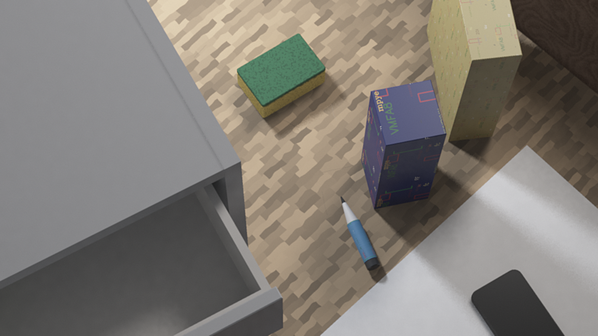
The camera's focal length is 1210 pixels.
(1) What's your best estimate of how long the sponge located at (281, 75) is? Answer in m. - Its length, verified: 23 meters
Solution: I think there's been a mix-up: it looks like 0.1 meters, not 23 meters.
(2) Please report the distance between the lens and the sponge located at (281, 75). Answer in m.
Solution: Approximately 1.55 meters
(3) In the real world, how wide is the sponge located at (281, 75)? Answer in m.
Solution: Approximately 0.07 meters
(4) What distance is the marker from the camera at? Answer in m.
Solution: Approximately 1.49 meters
